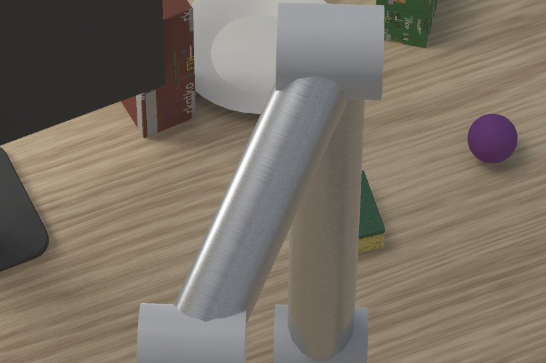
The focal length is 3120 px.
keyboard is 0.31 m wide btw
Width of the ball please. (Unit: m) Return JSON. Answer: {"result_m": 0.06}
